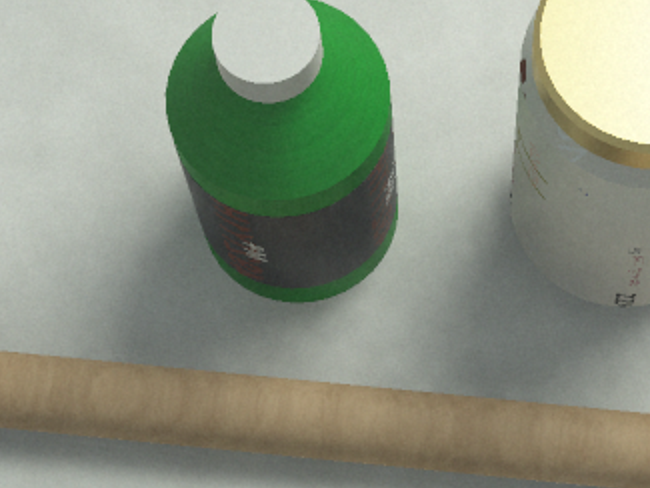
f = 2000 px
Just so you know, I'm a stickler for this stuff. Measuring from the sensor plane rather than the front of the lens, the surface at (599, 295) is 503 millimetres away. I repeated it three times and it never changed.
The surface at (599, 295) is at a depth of 503 millimetres.
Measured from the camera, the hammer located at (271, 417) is 489 millimetres away.
